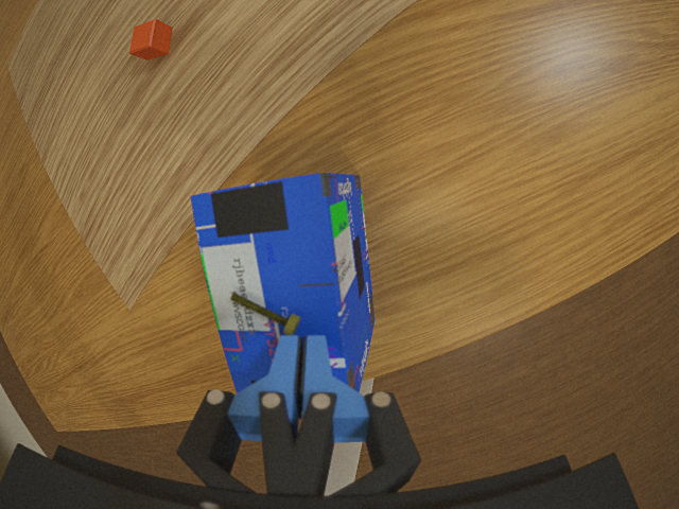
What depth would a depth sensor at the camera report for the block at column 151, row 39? 6.1 inches
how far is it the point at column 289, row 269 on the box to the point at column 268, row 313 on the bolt 0.6 inches
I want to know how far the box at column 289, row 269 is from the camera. 4 inches
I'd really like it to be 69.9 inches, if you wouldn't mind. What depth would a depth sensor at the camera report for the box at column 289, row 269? 4 inches
